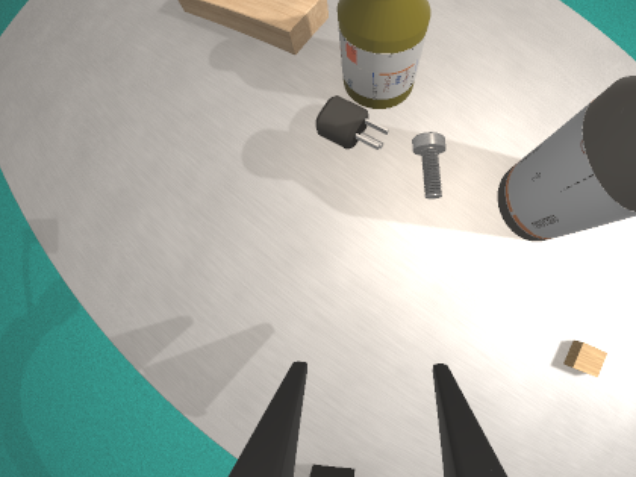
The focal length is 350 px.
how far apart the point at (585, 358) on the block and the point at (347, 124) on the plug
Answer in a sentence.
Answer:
The straight-line distance between the point at (585, 358) on the block and the point at (347, 124) on the plug is 9.2 inches.
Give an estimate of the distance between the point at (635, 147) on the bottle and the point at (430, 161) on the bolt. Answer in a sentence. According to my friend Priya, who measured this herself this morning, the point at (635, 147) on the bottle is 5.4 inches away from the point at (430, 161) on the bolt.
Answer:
From the point at (635, 147) on the bottle to the point at (430, 161) on the bolt it is 5.4 inches.
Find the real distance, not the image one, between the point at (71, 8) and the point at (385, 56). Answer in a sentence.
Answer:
Measured point to point, the point at (71, 8) and the point at (385, 56) are 17.4 inches apart.
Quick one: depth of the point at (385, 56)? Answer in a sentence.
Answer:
Along the camera's viewing axis, the point at (385, 56) is 7 inches out.
